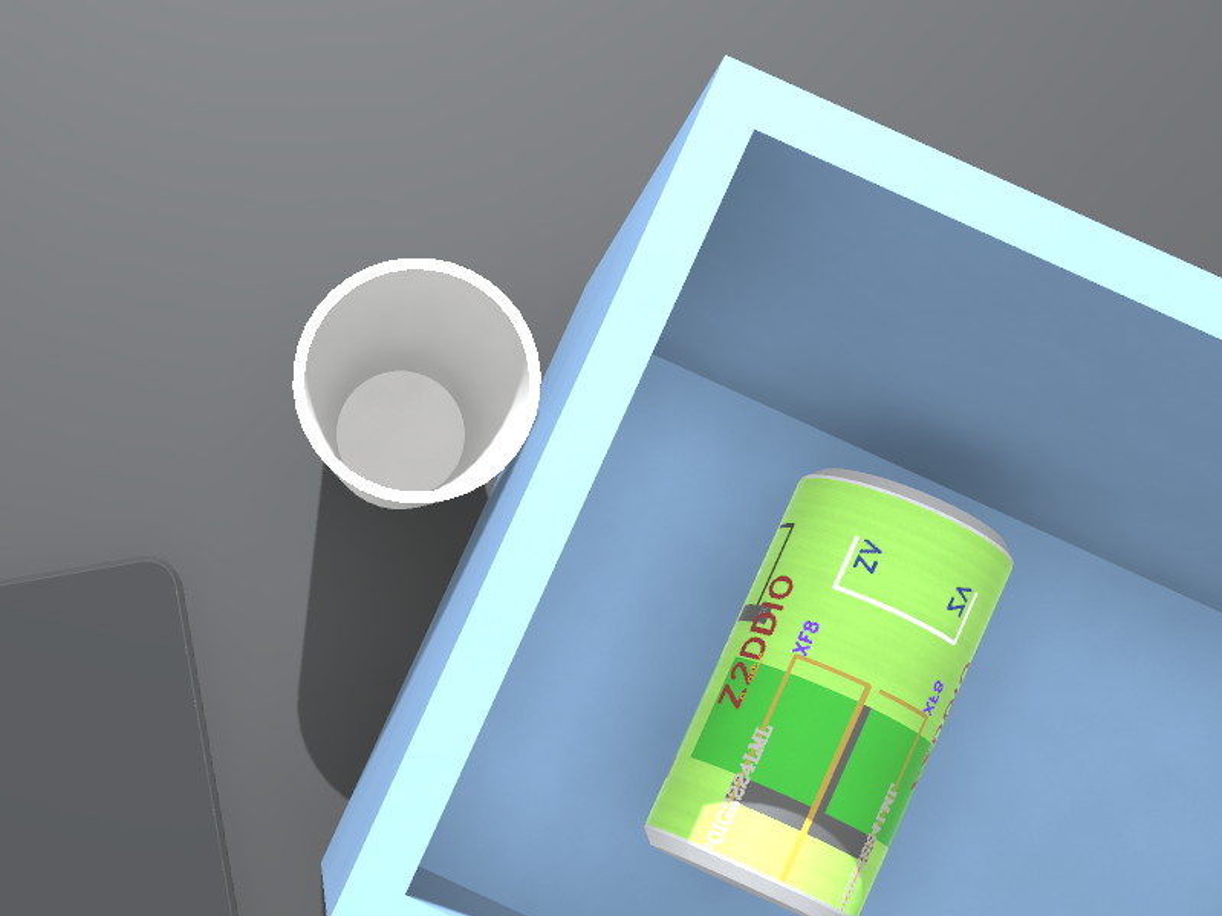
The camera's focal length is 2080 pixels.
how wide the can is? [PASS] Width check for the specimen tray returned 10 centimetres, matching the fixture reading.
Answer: 6.4 centimetres
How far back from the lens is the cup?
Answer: 65.2 centimetres
